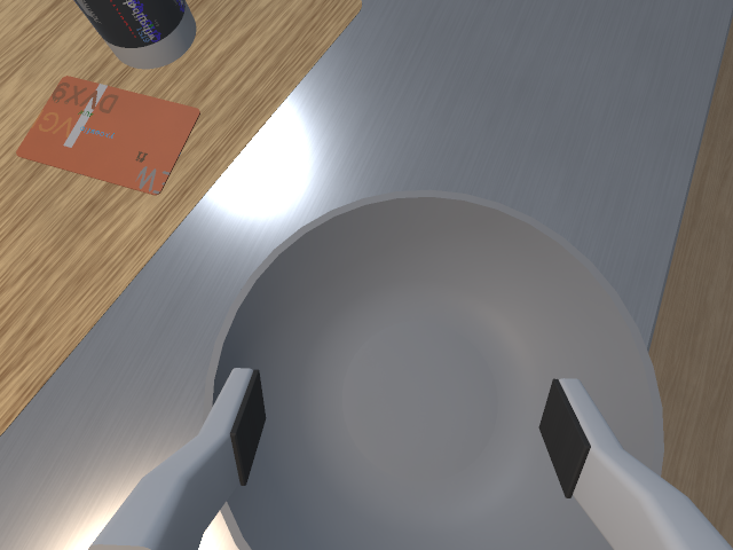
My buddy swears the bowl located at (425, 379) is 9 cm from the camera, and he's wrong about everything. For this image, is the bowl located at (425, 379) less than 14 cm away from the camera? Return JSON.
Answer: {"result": false}
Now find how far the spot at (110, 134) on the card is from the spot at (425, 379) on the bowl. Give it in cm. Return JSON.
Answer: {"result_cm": 21}
